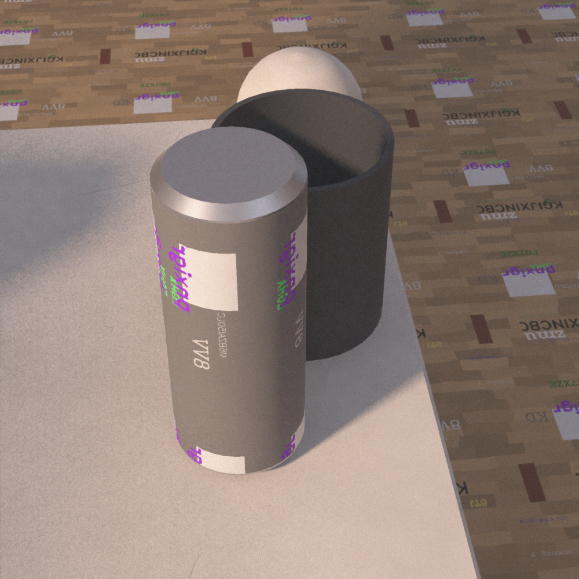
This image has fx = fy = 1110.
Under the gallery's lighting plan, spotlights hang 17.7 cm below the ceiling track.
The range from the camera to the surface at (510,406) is 149.6 cm.
